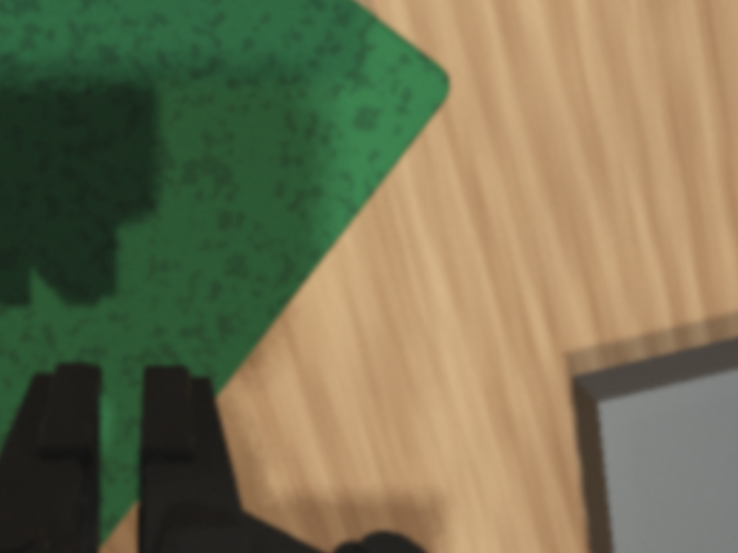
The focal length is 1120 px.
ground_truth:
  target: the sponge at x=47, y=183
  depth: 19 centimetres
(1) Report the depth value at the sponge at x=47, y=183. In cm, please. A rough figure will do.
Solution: 19
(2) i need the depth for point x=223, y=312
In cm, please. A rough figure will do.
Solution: 20
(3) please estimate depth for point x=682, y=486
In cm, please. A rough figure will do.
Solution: 29
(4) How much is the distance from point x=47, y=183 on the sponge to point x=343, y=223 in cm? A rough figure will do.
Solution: 5
